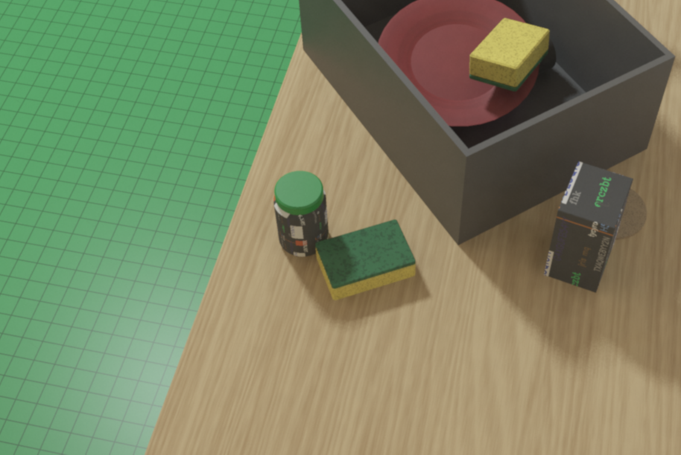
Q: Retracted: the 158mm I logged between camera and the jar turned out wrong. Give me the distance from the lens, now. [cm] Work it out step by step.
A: Actual size ~ 5.9 cm
Opposite edges: (276, 217), (326, 210)
Apparent size = sqrt((326 - 276)**2 + (217 - 210)**2) = 50 px
Focal length ~ 1050 px
Distance = focal length * actual size / apparent size = 1050 * 5.9 / 50 = 123.9 cm
